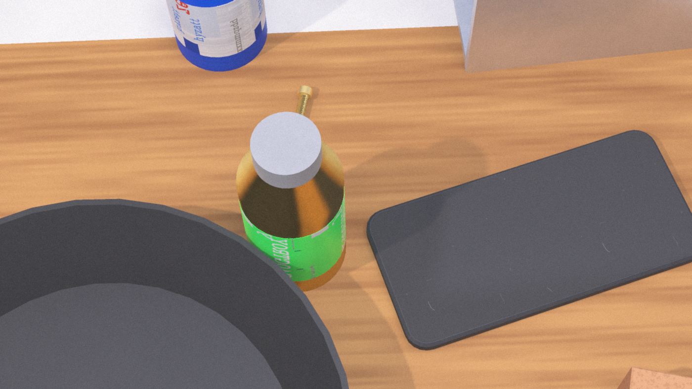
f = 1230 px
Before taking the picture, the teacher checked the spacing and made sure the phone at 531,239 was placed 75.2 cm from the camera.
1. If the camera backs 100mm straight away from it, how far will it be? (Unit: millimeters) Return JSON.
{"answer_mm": 852}
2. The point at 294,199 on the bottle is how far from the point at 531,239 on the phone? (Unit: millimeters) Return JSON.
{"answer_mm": 176}
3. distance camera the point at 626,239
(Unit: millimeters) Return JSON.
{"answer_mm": 751}
